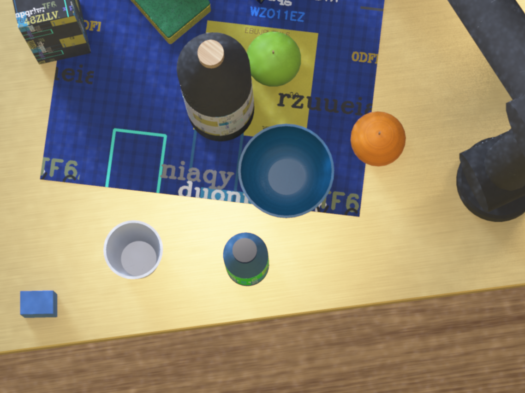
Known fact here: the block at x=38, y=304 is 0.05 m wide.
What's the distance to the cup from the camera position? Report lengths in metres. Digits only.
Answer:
2.69
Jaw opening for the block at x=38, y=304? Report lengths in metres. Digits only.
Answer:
0.05
